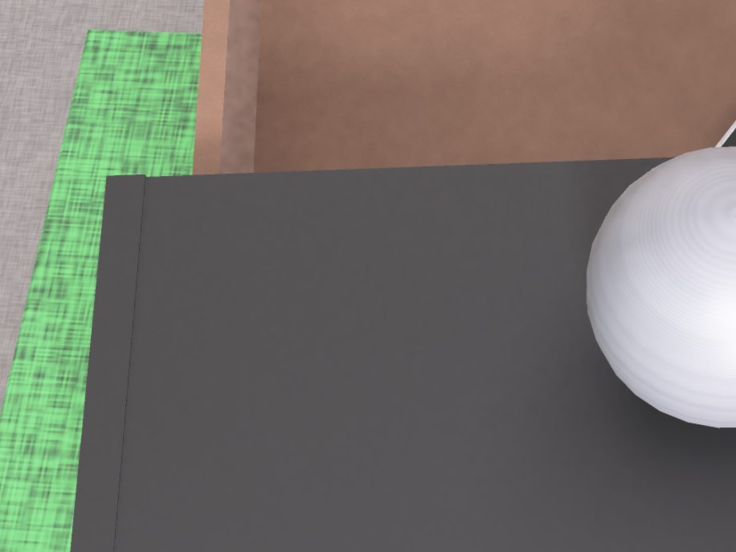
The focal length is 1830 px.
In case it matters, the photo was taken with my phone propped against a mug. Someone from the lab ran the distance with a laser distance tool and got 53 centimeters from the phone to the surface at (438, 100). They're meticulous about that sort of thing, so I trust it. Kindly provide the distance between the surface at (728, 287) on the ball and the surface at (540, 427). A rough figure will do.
Approx. 6 centimeters.

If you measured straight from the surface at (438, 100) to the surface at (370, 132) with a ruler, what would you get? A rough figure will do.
Approx. 2 centimeters.

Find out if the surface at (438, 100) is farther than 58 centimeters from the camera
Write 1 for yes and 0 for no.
0

